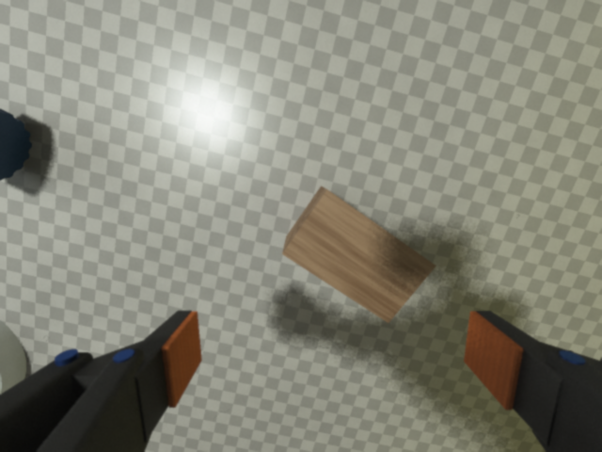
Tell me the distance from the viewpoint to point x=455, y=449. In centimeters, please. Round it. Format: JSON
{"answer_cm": 22}

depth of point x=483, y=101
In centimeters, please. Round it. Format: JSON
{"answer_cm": 16}

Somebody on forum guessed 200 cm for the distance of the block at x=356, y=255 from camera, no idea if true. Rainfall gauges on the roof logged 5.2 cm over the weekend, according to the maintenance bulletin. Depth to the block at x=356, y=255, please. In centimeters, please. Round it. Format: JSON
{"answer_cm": 14}

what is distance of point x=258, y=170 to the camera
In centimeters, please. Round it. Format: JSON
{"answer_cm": 17}

